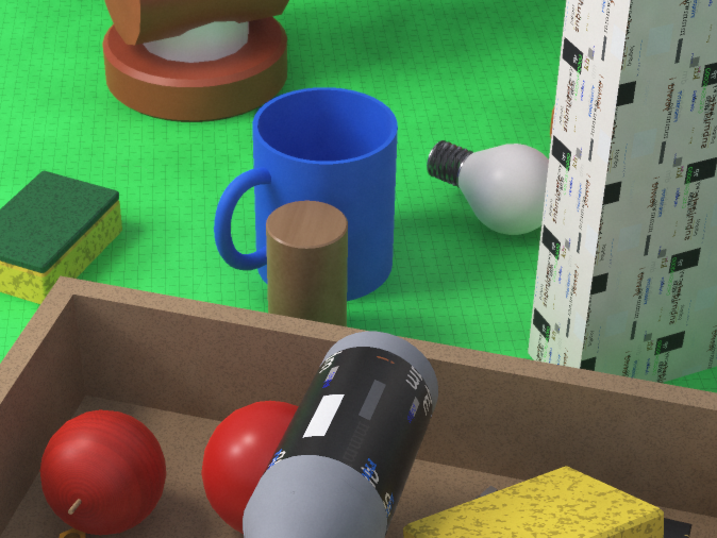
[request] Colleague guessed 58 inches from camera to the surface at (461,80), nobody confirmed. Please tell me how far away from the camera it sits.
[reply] Depth: 45.8 inches.
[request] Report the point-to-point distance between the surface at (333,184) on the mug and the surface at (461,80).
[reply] They're about 11.8 inches apart.
